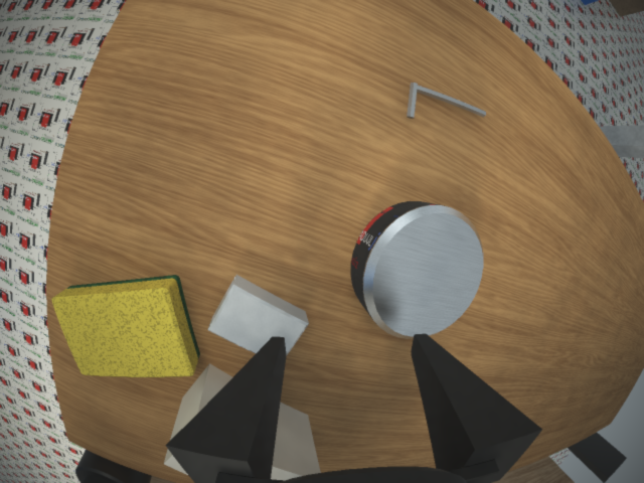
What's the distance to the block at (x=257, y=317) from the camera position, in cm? 16 centimeters.
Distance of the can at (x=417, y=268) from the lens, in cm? 16 centimeters.
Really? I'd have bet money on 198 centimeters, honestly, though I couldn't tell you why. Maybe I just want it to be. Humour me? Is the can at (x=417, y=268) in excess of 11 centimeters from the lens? Yes.
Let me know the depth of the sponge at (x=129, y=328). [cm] 14 centimeters.
